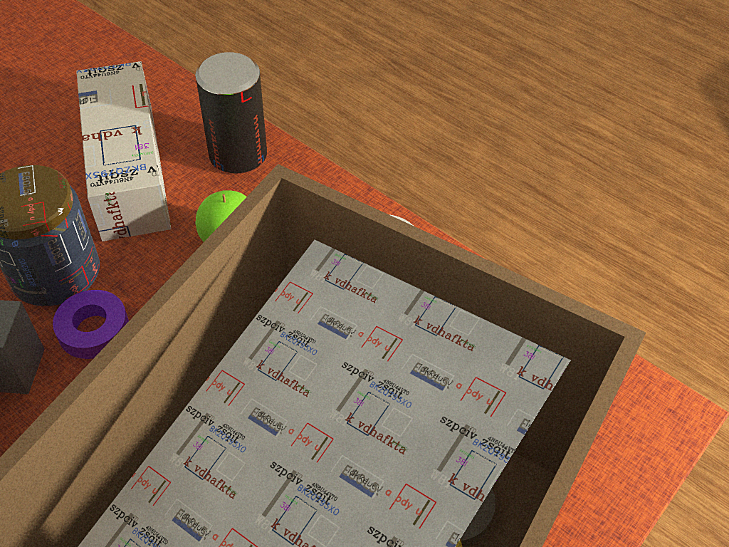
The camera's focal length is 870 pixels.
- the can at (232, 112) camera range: 901 mm
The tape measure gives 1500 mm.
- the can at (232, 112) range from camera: 1500 mm
